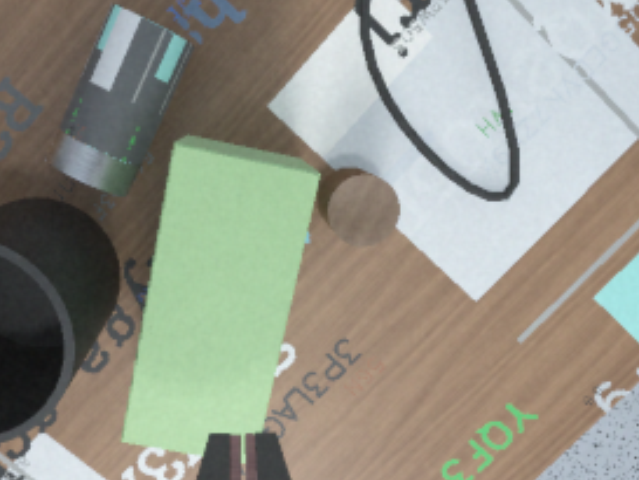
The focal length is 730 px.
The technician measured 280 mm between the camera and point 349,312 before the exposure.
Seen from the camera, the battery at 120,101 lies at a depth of 228 mm.
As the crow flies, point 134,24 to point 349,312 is 129 mm.
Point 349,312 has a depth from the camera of 280 mm.
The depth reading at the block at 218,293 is 206 mm.
